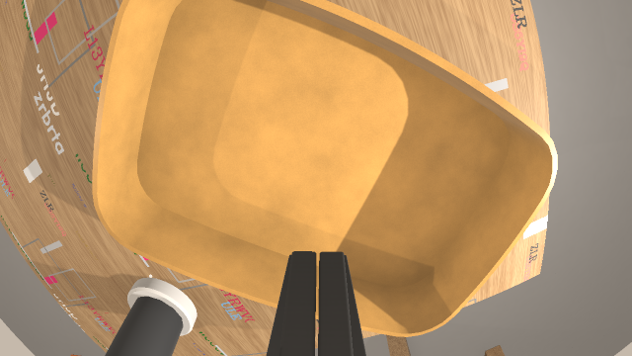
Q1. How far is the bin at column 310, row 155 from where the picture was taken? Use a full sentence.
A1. The camera sees the bin at column 310, row 155 at a depth of 23.1 cm.

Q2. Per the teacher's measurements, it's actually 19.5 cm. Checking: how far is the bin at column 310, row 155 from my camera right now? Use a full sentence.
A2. The bin at column 310, row 155 sits 19.5 cm from the camera.

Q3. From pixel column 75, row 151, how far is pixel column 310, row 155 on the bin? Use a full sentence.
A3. Measured point to point, pixel column 310, row 155 on the bin and pixel column 75, row 151 are 20.3 cm apart.

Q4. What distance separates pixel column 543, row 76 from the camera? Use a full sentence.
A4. In camera coordinates, pixel column 543, row 76 has a depth of 16.8 cm.

